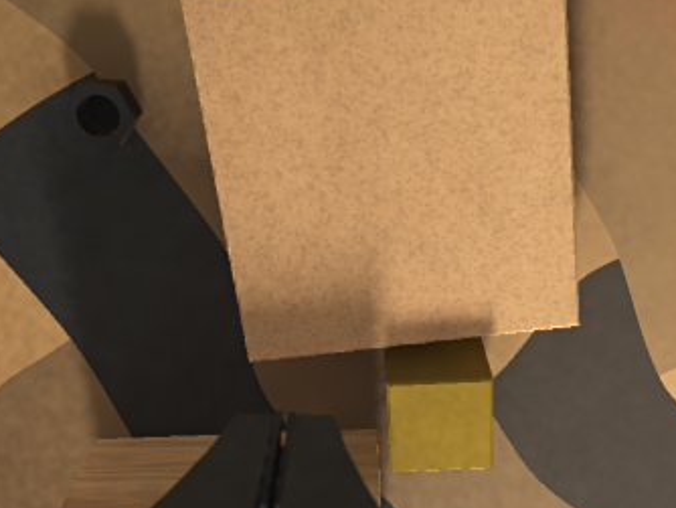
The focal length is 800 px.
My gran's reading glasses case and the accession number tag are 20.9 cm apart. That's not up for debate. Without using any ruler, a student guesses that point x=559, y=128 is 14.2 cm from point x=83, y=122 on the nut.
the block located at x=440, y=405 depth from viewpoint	21 cm
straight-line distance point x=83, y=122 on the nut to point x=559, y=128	12.1 cm
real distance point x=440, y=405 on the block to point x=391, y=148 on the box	6.9 cm
